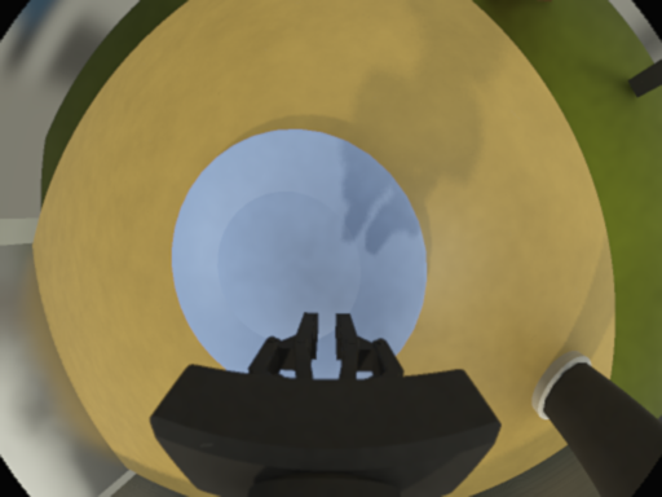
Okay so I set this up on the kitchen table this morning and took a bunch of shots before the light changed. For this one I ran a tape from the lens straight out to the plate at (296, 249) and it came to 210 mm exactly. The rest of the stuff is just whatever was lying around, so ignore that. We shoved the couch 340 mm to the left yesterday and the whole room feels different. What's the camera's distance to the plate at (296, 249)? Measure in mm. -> 210 mm
